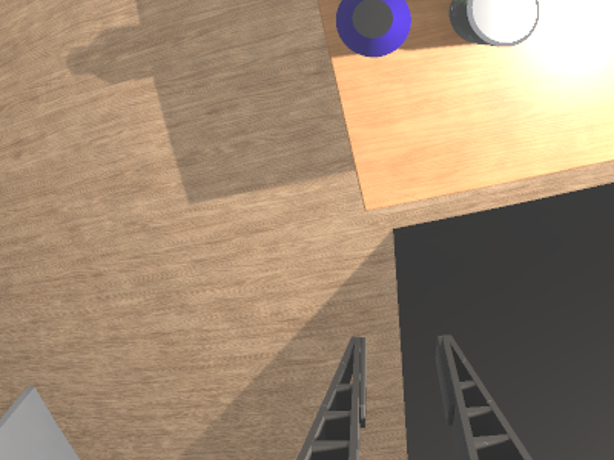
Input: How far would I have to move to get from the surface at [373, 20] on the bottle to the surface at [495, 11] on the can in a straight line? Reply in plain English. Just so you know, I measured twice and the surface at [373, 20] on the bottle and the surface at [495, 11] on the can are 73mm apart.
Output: Based on your figure, 73mm.
